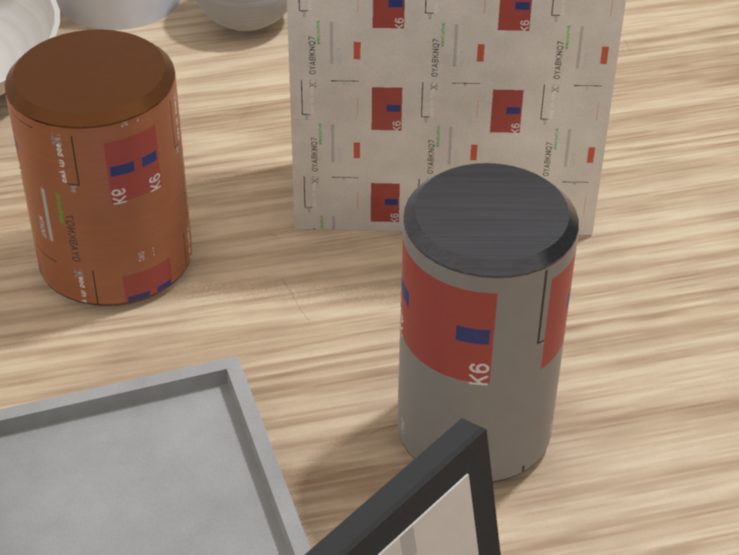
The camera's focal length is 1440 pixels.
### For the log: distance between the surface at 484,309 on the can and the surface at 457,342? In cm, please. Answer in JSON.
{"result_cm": 2.1}

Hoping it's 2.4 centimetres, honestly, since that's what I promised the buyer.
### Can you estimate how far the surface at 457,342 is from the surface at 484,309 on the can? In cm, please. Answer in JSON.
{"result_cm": 2.1}

